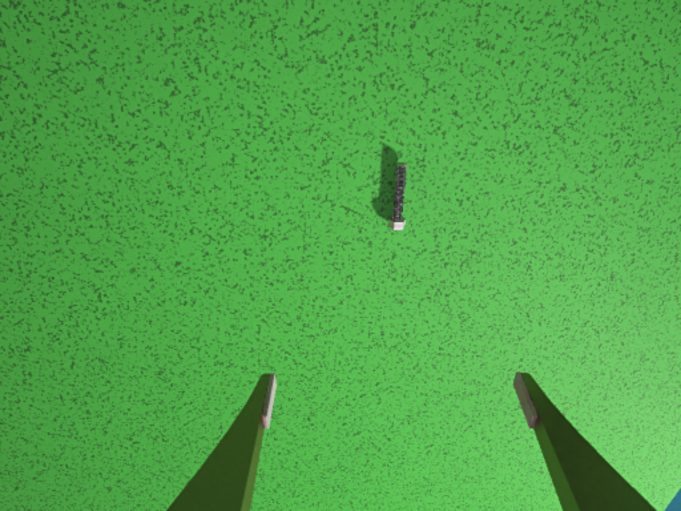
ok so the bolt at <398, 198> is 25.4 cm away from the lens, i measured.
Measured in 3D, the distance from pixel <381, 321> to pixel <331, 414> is 8.6 cm.
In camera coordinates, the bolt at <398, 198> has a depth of 25.4 cm.
